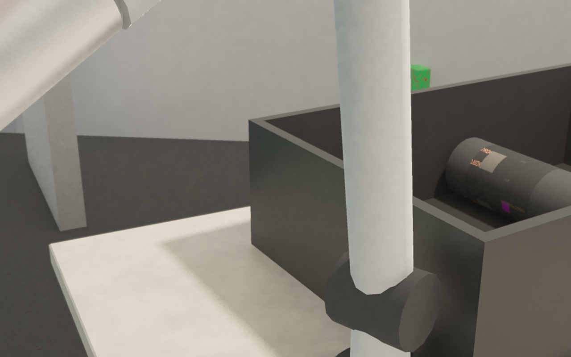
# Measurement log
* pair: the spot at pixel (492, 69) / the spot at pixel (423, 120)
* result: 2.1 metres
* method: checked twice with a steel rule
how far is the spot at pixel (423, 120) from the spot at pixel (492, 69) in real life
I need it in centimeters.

From what you told me, 210 centimeters.

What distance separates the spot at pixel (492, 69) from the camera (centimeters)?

That's 292 centimeters.

